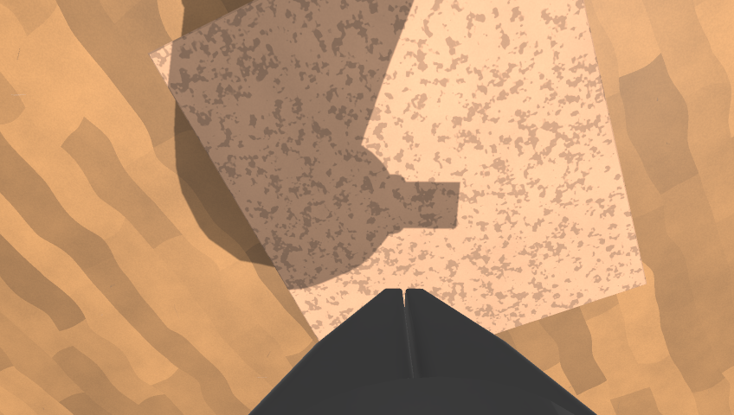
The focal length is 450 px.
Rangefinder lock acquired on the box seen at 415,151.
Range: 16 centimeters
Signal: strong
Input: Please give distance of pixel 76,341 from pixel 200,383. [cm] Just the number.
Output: 6.2
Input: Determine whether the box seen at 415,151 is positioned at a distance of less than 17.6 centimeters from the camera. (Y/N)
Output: Y
